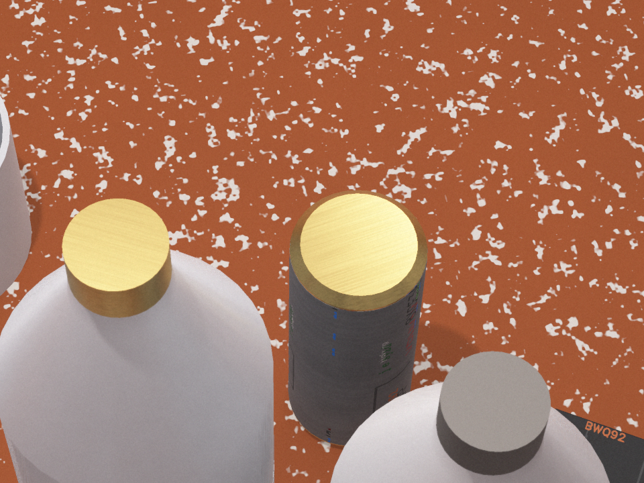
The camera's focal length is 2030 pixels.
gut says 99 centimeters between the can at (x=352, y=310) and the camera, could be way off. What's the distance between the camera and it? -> 76.6 centimeters
